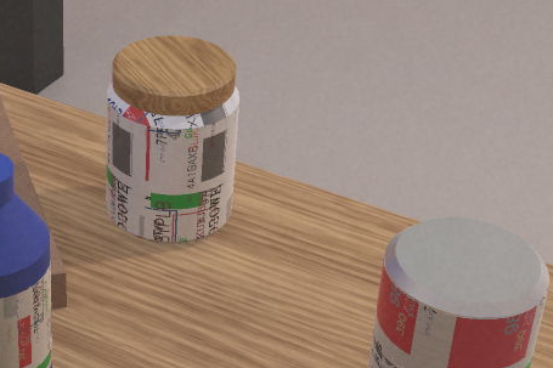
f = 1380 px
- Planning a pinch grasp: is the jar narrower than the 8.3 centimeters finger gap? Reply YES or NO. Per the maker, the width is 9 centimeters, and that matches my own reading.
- NO
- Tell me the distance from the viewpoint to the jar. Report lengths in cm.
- roughly 93.8 centimeters
